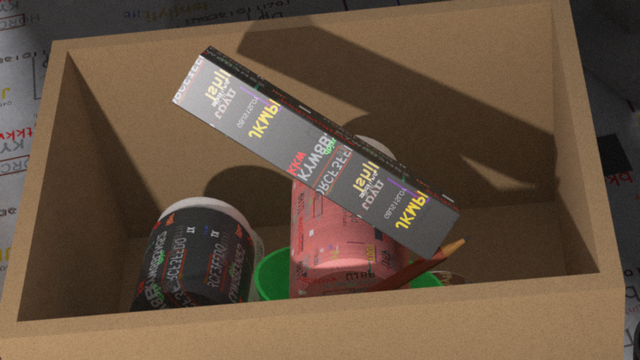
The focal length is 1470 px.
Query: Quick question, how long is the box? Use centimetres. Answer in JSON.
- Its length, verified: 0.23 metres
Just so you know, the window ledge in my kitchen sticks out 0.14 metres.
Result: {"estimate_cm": 23}
